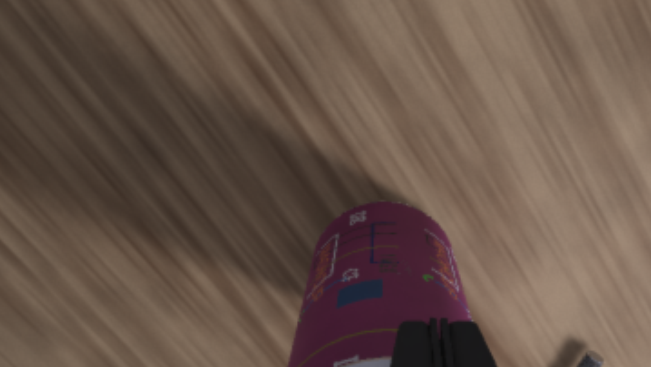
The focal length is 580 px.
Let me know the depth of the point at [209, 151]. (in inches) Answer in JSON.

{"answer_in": 10.2}

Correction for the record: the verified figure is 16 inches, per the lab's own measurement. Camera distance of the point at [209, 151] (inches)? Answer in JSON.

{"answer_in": 16}

